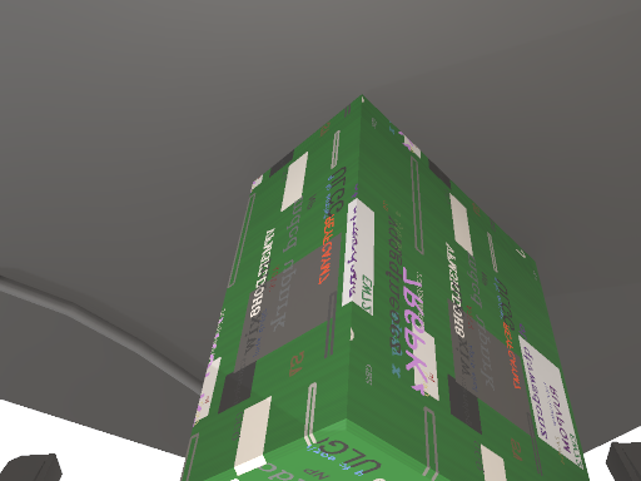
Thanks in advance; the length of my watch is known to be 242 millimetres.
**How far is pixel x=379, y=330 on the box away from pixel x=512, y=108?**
around 59 millimetres

